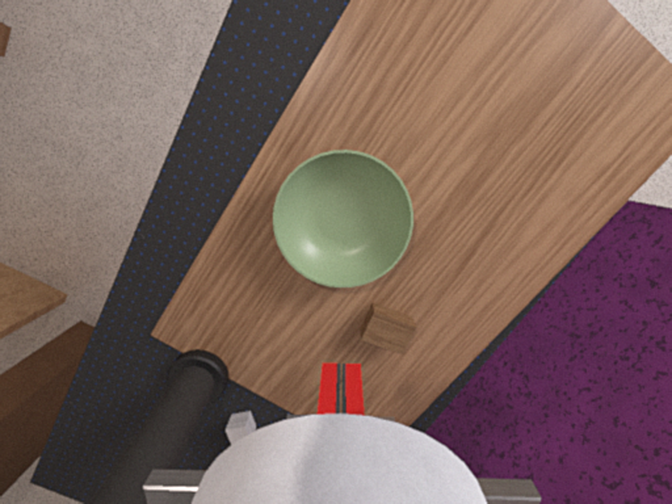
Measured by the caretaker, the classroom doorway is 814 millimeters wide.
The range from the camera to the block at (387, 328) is 467 millimeters.
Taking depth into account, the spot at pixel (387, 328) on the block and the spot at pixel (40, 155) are 1500 millimeters apart.
